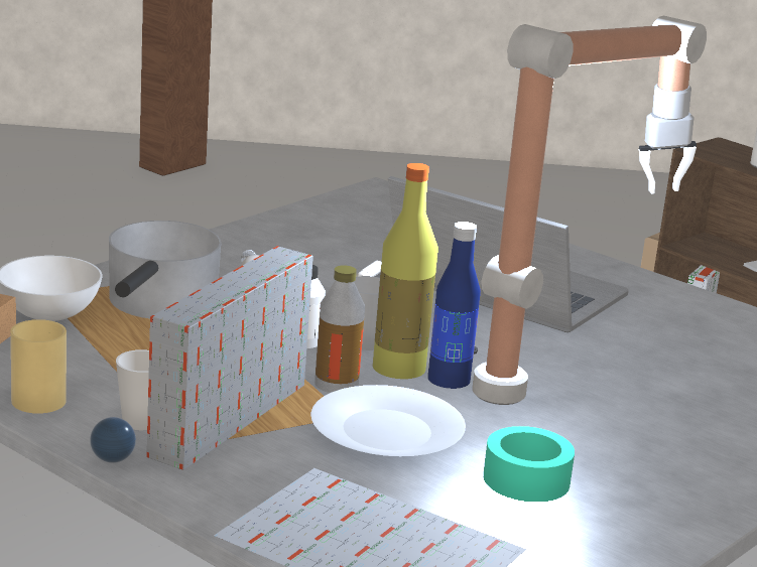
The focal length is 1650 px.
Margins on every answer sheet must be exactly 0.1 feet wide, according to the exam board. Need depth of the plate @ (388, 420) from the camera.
Roughly 7.2 feet.

